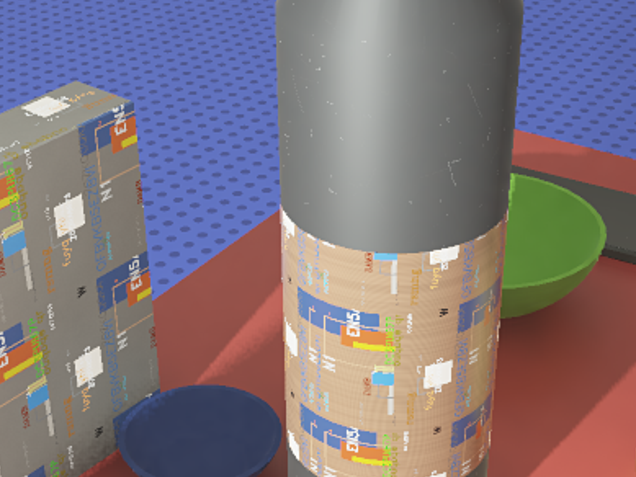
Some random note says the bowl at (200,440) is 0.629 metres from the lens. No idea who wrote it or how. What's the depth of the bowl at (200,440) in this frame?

The depth is 0.618 metres.

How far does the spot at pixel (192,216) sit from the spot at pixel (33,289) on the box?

2.028 metres or so.

